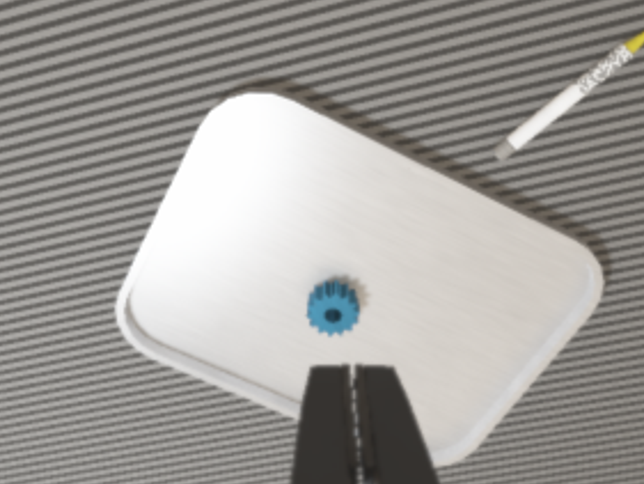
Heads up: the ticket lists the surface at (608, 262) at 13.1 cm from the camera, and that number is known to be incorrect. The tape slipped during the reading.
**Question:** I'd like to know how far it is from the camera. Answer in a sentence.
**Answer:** The distance between the lens and the surface at (608, 262) is 46.1 cm.

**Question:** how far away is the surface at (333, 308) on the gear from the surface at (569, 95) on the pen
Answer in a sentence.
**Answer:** The 3D distance between the surface at (569, 95) on the pen and the surface at (333, 308) on the gear comes to 20.3 cm.

